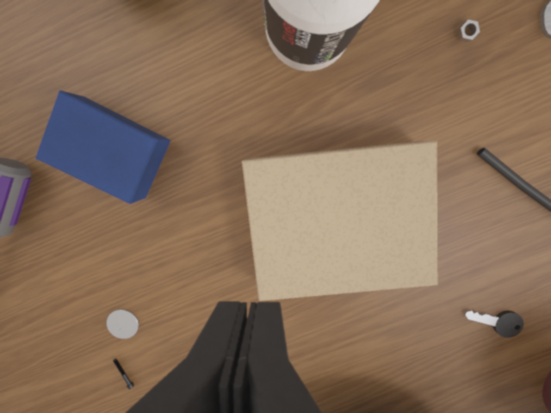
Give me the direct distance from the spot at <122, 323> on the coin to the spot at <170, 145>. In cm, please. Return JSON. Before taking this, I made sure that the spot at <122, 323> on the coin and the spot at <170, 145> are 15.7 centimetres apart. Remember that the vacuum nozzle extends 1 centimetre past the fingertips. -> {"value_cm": 15.7}
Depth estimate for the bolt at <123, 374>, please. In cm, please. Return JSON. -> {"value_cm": 27.7}
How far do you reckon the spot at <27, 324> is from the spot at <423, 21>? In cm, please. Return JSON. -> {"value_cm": 39.9}
